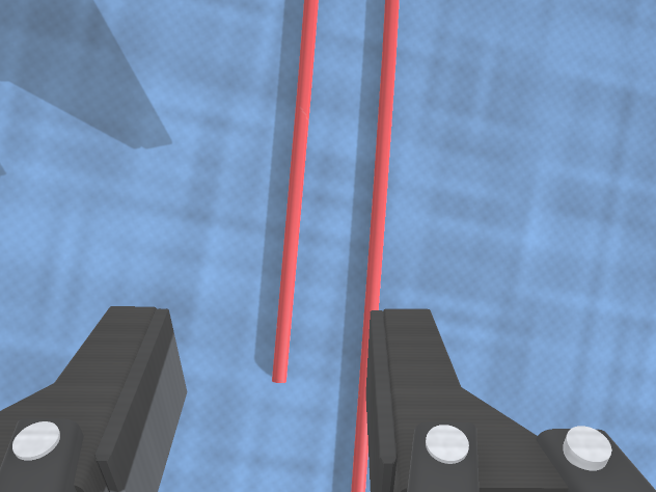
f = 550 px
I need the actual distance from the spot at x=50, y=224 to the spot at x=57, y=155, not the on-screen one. It comes to 1.4 cm.
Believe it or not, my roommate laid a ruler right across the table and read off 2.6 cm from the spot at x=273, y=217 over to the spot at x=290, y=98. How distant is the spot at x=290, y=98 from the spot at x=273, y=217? It comes to 2.6 cm.
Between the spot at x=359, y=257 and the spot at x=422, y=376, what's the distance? It comes to 5.2 cm.
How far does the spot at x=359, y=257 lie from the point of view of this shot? That's 12 cm.
